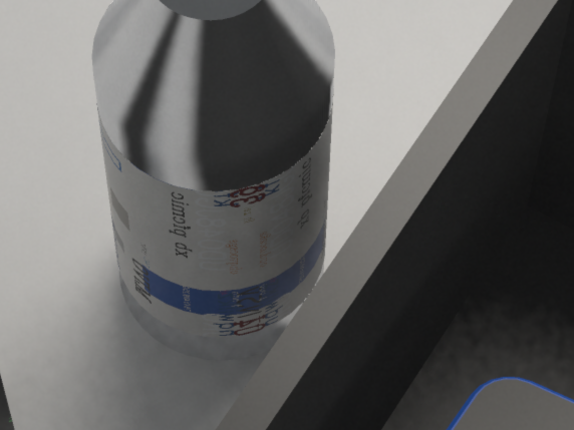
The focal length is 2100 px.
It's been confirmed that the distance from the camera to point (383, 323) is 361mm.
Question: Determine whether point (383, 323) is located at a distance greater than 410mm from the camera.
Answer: no

